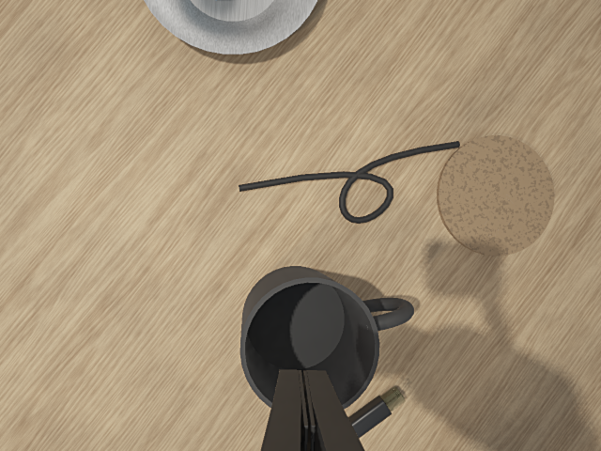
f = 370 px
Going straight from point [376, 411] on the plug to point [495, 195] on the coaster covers 7.9 inches.
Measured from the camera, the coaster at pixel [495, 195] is 12.6 inches away.
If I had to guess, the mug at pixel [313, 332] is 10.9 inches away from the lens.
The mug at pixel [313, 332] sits 11.7 inches from the camera.
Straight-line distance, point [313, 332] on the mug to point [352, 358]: 1.8 inches.
